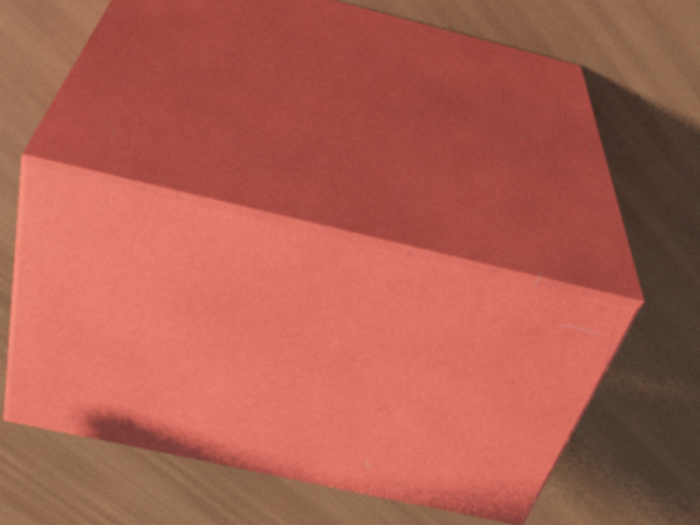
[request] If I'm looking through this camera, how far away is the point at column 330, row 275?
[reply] Approx. 142 millimetres
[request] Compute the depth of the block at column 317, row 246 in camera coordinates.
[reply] Approx. 139 millimetres
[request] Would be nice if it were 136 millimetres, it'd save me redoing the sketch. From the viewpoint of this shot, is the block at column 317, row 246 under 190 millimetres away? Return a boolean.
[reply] True
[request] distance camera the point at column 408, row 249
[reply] Approx. 139 millimetres
